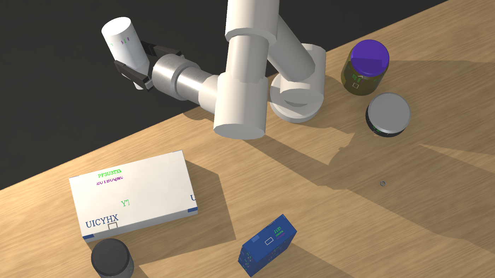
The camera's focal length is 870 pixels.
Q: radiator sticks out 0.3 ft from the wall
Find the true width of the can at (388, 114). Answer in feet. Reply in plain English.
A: Edge to edge, the can at (388, 114) spans 0.3 ft.
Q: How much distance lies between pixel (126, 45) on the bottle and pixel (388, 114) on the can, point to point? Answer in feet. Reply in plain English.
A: In the real scene, pixel (126, 45) on the bottle and pixel (388, 114) on the can are separated by 1.7 ft, point to point.
